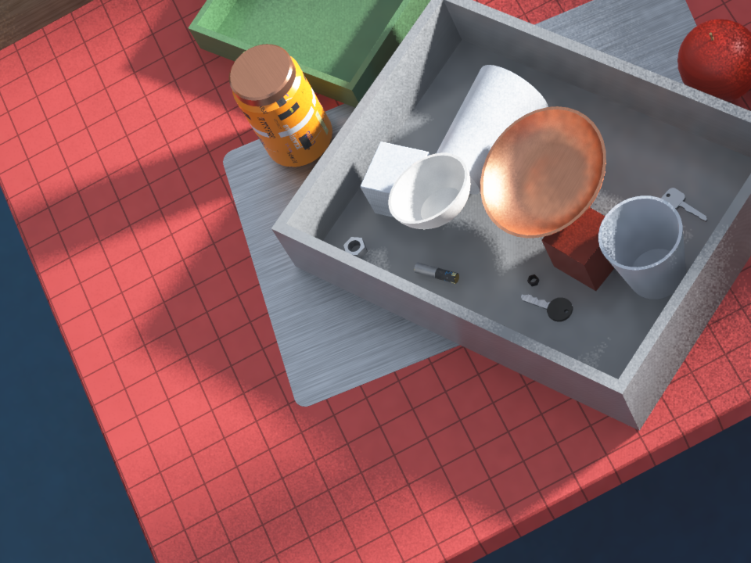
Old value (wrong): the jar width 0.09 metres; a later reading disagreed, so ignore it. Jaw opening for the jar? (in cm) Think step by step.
Depth ≈ 260.9 cm
Endpoints: (249, 123), (311, 86)
Apparent size = √((311 - 249)² + (123 - 86)²) = 72 px
Focal length ≈ 2690 px
Physical size = depth · apparent size / focal length = 260.9 · 72 / 2690 = 7.0 cm
